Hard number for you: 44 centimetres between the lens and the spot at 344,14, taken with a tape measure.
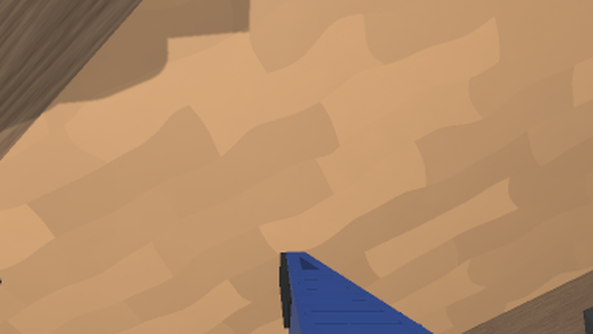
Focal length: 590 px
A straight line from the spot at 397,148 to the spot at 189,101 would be 20 centimetres long.
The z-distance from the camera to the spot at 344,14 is 44 centimetres.
